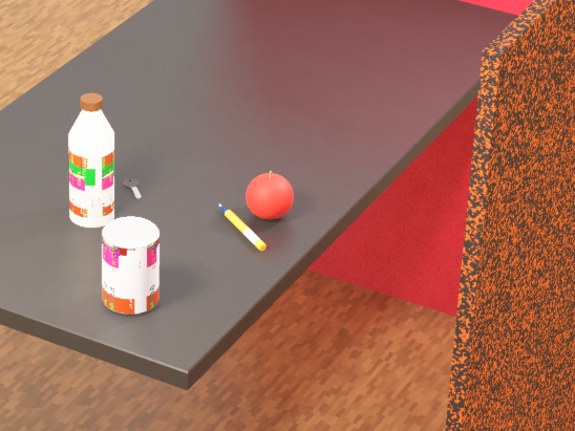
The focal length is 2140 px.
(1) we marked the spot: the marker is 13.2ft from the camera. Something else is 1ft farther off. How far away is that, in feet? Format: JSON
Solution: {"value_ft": 14.2}
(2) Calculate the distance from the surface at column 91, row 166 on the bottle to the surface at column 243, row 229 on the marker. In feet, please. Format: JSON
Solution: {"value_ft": 1}
